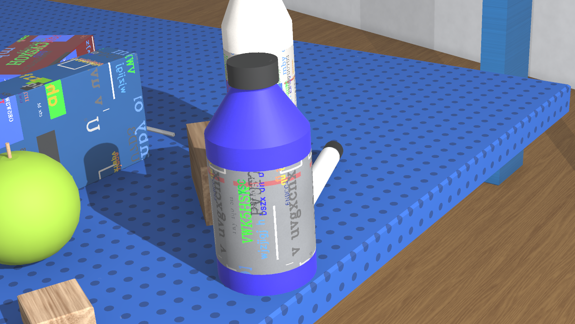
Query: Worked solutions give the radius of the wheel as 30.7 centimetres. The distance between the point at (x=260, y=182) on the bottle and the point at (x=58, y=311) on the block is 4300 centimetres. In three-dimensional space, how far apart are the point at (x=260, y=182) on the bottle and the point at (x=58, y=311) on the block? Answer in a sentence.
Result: It looks closer to 13.7 centimetres, so I'd double-check that 4300 centimetres.
